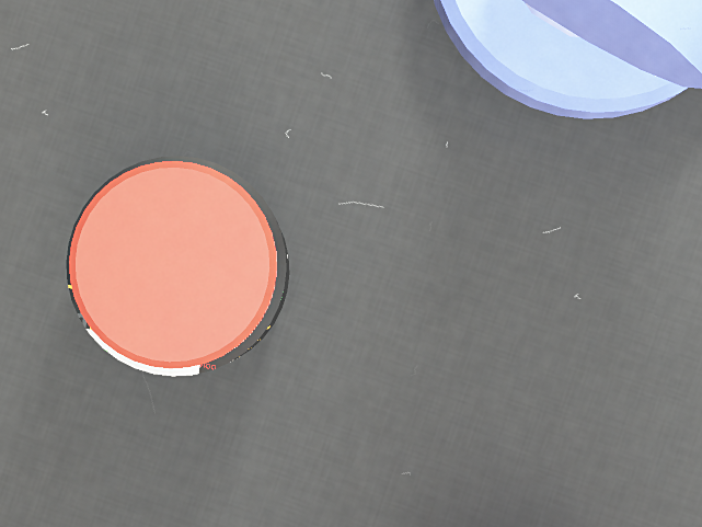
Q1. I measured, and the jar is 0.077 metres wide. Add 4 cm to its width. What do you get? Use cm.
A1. 11.7 cm.

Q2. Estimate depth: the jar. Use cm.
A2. 87.5 cm.

